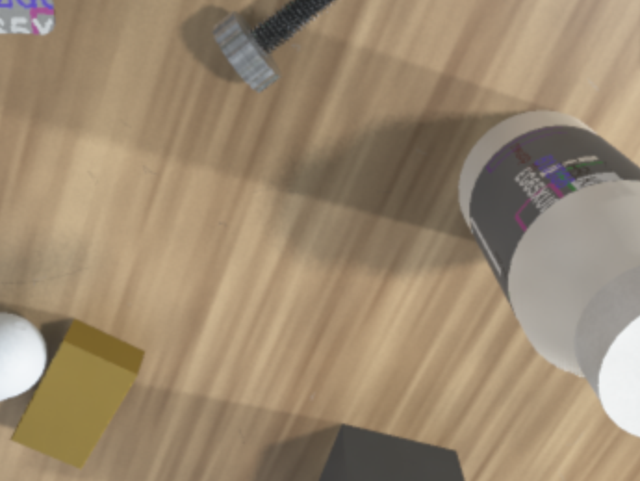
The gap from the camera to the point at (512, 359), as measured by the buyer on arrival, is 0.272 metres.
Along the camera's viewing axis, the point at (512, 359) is 0.272 metres out.
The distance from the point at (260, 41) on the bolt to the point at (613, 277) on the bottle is 0.112 metres.
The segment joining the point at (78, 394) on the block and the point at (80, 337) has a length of 0.02 metres.
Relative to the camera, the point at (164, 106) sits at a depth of 0.231 metres.
